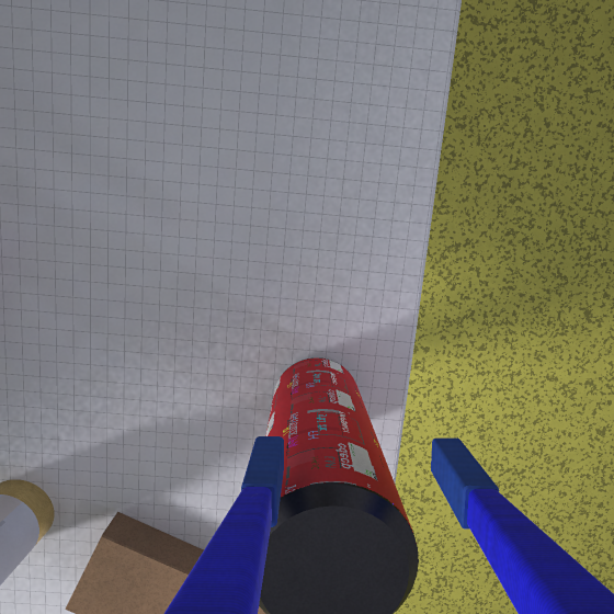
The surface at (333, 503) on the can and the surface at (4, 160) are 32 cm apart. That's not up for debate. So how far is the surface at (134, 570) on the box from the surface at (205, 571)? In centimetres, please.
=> 28.5 cm
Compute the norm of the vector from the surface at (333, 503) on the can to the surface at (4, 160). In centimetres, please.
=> 32 cm
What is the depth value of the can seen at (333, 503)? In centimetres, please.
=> 14.1 cm
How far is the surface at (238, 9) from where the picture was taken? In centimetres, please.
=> 26.7 cm
